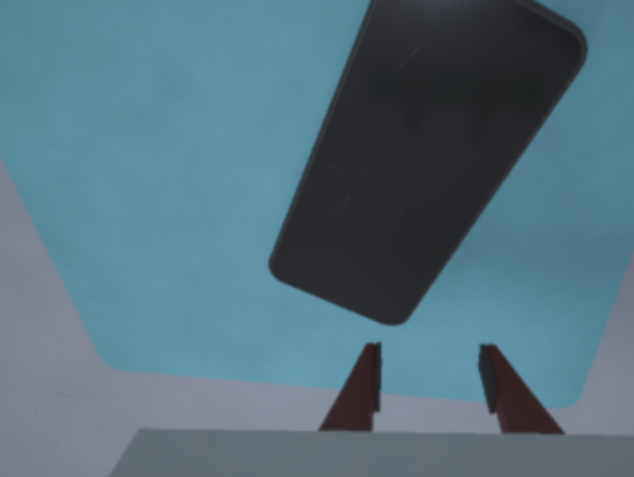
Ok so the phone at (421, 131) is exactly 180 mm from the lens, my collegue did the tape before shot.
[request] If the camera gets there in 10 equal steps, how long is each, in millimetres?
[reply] 18 mm
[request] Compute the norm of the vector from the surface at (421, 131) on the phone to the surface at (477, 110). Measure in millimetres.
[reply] around 20 mm
